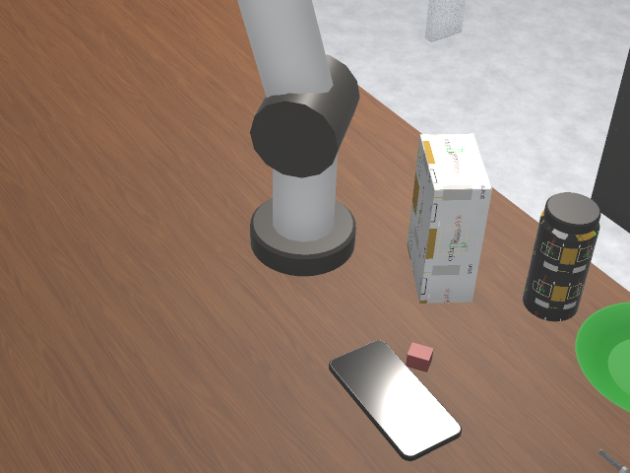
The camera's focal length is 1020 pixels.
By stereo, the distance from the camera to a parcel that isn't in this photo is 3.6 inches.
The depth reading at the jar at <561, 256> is 44.1 inches.
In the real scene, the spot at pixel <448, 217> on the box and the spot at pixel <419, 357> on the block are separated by 6.1 inches, point to point.
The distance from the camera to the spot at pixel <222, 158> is 55.8 inches.
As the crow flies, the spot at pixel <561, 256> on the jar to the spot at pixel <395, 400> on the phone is 9.5 inches.
